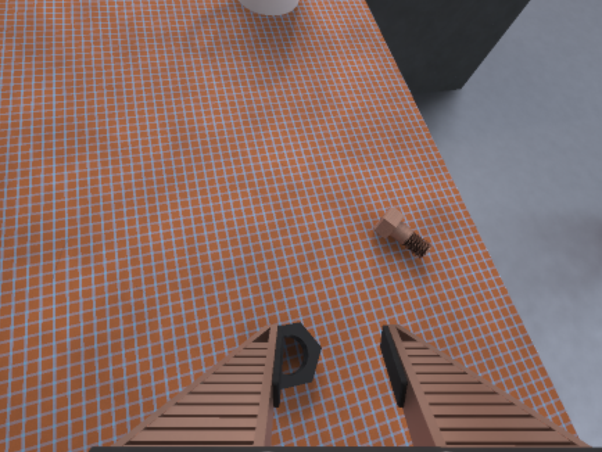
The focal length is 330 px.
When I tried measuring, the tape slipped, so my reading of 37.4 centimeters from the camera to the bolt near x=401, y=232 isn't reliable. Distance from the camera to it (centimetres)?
About 26.9 centimeters.
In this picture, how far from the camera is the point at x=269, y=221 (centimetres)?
About 27.6 centimeters.
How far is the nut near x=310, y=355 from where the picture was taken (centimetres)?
About 22 centimeters.
